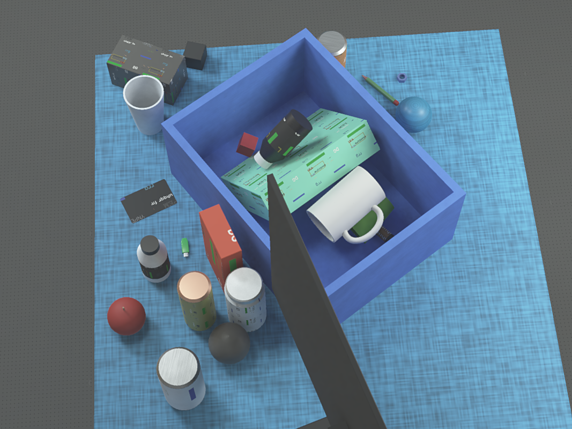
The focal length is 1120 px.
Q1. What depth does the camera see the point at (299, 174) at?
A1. approximately 1.79 meters

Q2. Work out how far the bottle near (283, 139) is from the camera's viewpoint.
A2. approximately 1.79 meters

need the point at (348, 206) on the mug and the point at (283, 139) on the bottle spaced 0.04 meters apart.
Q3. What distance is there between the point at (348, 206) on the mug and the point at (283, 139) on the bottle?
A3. approximately 0.15 meters

